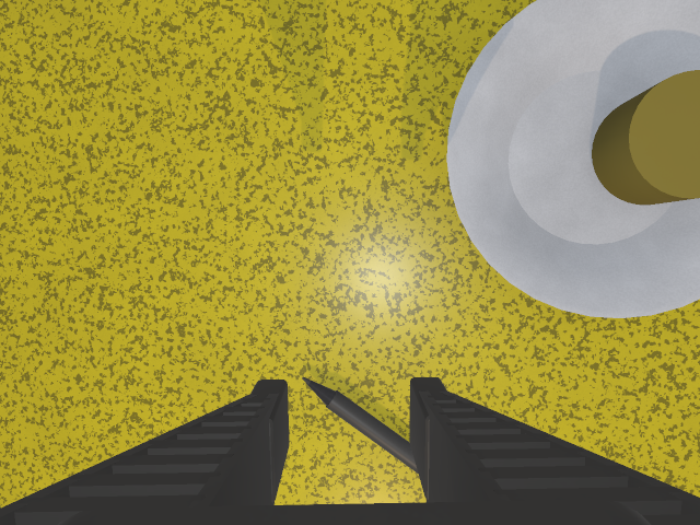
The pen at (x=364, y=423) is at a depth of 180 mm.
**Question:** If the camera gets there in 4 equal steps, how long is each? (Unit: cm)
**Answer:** That would be 4.5 cm.

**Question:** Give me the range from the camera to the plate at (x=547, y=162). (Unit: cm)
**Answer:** The depth is 17.2 cm.

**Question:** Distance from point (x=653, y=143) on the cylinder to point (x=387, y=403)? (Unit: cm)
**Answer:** 15.9 cm

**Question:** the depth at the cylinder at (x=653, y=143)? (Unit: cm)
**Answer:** Depth: 14.2 cm.

